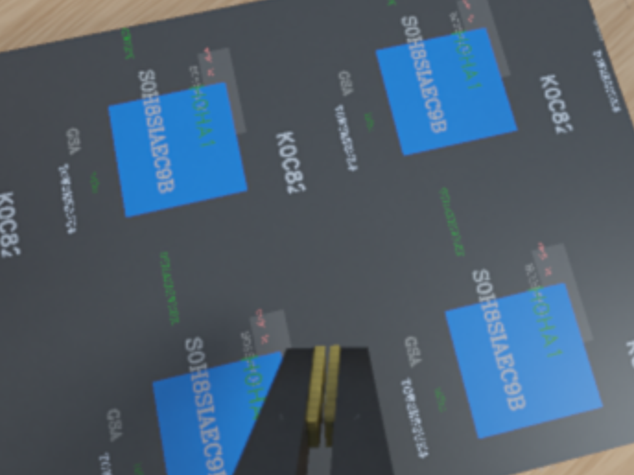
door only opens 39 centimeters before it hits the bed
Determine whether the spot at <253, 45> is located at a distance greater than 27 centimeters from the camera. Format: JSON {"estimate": false}
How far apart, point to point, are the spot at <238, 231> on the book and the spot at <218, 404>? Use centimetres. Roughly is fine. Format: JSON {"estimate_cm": 5}
